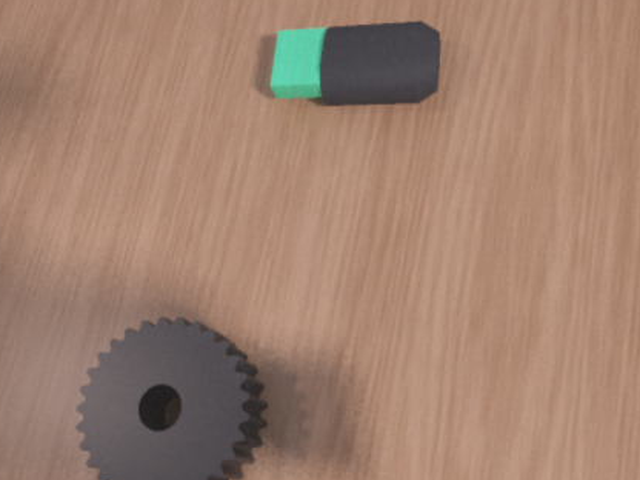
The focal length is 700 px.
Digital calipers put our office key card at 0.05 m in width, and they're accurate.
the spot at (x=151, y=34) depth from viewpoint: 0.29 m
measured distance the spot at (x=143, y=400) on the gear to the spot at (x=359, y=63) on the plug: 0.13 m
